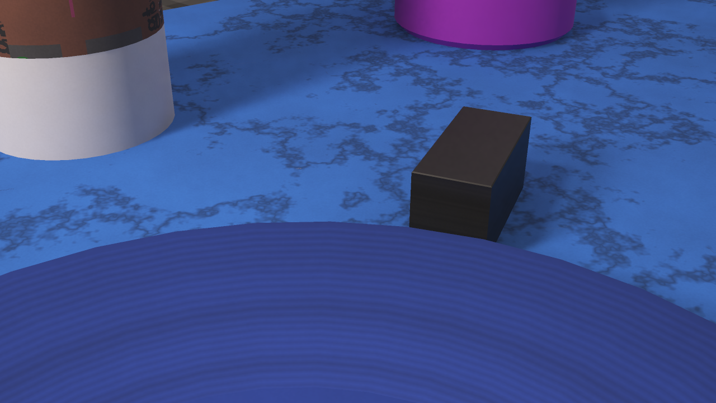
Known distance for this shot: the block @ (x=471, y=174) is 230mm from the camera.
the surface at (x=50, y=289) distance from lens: 199mm
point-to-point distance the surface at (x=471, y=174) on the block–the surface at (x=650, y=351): 73mm
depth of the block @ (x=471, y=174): 230mm
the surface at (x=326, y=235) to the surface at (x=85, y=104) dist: 126mm
